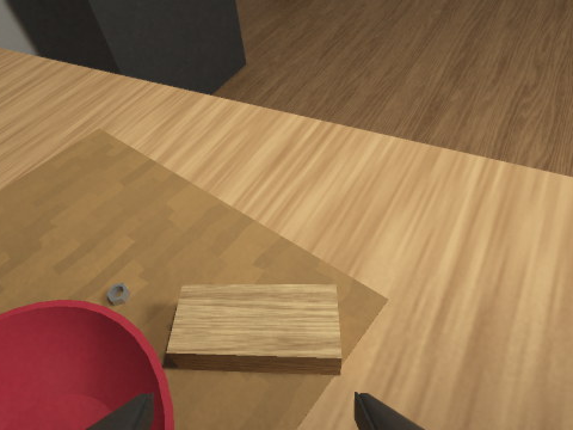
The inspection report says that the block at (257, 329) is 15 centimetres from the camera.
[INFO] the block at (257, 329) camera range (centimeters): 15
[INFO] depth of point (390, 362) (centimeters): 15.9
